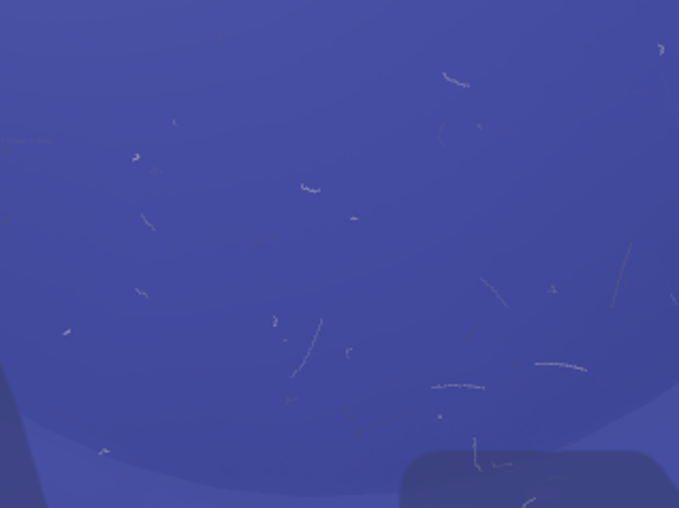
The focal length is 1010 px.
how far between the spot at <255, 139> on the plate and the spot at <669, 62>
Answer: I'd say 5.4 centimeters.
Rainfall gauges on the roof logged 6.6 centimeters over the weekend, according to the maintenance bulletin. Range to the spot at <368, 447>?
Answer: Close to 14.9 centimeters.
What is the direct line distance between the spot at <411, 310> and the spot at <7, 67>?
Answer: Approximately 6.3 centimeters.
